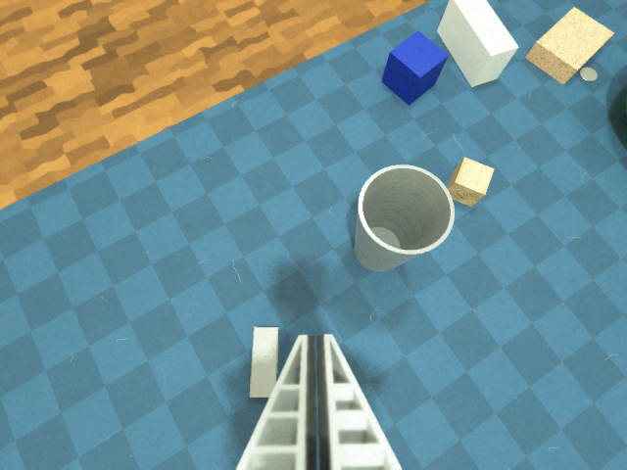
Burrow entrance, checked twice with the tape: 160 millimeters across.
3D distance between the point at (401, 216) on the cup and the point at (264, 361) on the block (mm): 188
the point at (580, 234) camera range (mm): 387
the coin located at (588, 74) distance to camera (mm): 450
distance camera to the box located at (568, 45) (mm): 433
